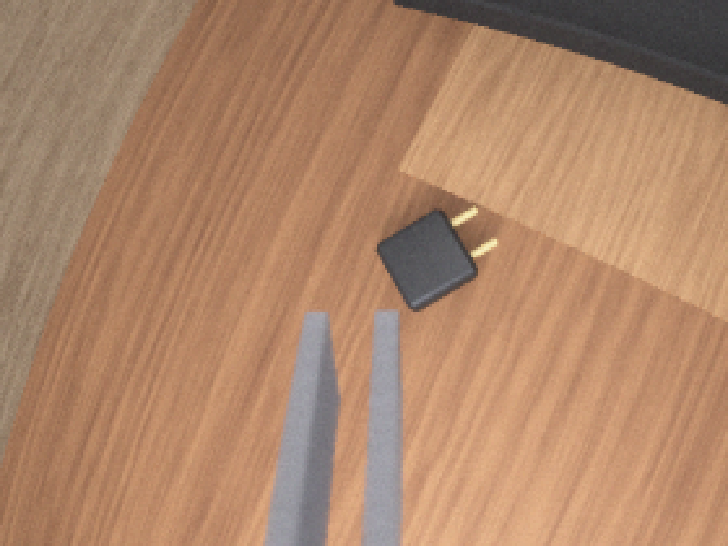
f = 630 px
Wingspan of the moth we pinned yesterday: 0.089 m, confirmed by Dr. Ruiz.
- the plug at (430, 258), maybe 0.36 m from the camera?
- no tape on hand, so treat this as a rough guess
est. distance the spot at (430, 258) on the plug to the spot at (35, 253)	1.34 m.
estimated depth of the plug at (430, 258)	0.3 m.
